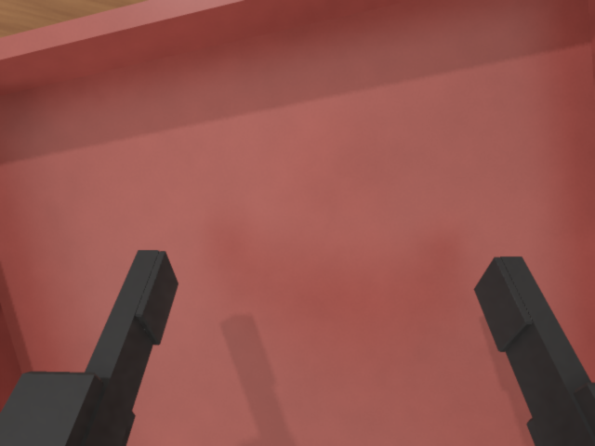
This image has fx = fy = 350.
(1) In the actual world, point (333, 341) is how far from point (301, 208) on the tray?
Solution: 63 mm.
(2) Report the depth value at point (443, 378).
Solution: 159 mm.
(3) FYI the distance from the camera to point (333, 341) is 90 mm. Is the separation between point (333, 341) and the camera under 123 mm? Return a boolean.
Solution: True
